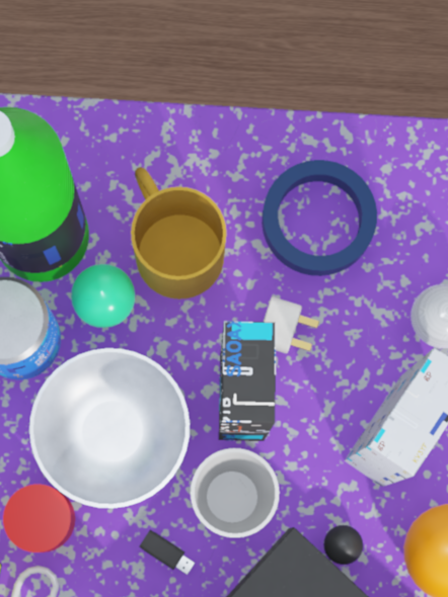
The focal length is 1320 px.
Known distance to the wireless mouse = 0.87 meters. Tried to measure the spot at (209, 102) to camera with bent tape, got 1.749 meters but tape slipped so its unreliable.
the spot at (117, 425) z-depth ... 1.179 meters
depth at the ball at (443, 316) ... 1.151 meters
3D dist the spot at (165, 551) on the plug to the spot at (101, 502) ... 0.074 meters
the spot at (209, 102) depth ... 2.115 meters
